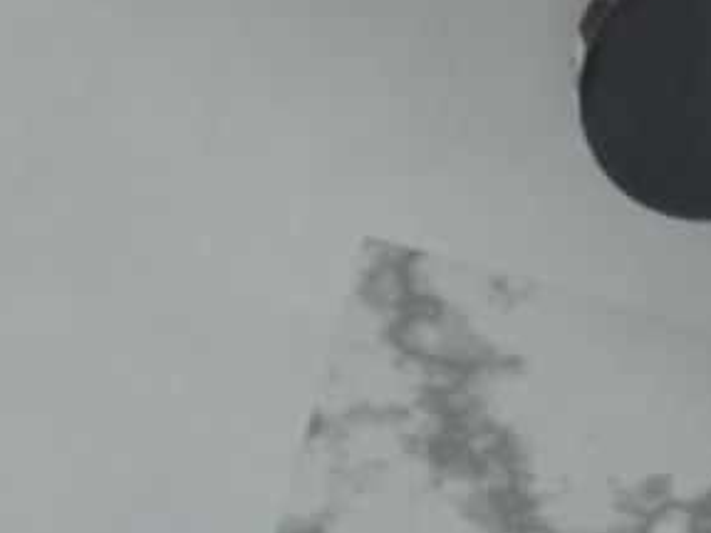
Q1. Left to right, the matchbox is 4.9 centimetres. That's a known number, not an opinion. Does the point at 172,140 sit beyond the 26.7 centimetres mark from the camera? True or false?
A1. True

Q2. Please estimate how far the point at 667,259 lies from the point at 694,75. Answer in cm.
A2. 8.3 centimetres

